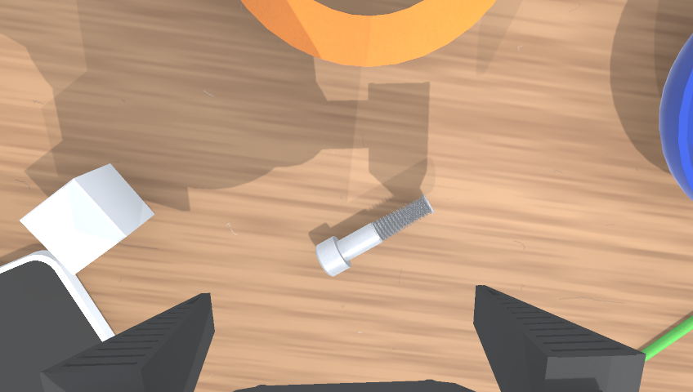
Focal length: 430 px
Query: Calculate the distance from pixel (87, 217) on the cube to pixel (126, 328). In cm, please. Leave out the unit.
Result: 7.2
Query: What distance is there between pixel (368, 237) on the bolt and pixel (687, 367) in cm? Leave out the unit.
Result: 18.1
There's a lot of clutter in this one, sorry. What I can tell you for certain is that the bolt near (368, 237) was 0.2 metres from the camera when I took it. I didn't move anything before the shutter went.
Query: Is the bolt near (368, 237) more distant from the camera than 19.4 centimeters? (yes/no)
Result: yes
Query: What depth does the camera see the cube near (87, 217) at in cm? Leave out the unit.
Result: 17.7
